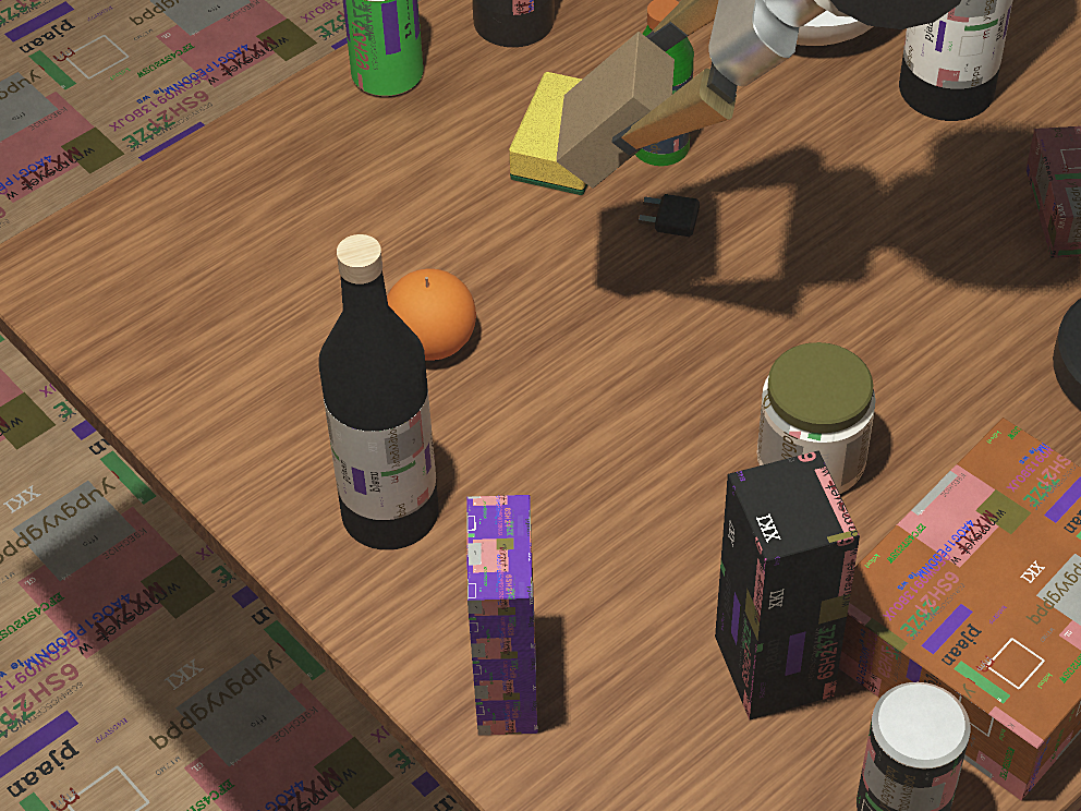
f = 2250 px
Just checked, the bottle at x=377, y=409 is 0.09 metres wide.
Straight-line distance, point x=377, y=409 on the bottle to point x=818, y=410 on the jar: 0.41 metres.
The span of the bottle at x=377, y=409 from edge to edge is 0.09 metres.
